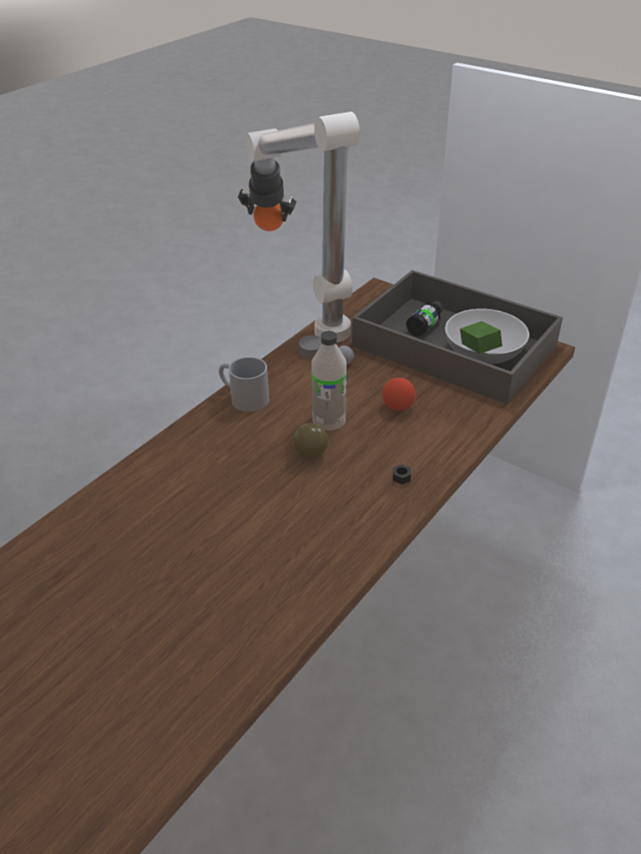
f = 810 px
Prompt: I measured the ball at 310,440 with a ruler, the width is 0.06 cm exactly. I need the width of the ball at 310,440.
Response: About 0.06m, going by the photo. Is 0.06 cm a typo?

